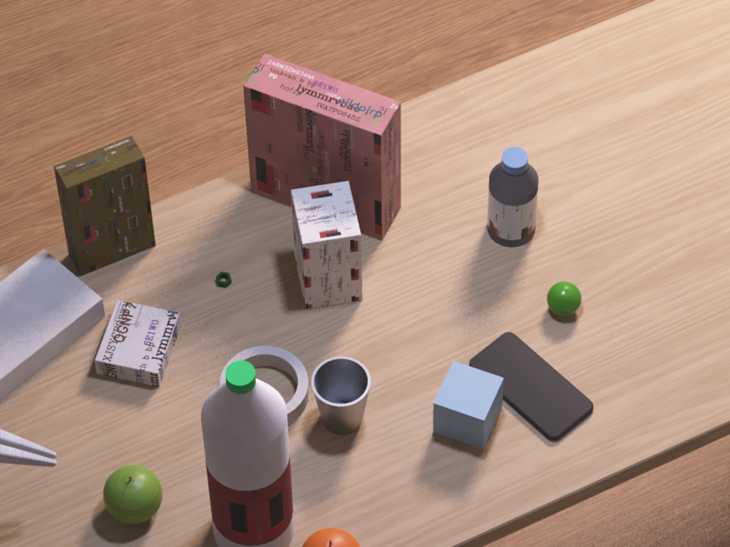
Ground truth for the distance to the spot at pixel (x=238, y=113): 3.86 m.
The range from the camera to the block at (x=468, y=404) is 2.71 m.
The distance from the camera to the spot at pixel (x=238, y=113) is 3.86 m.
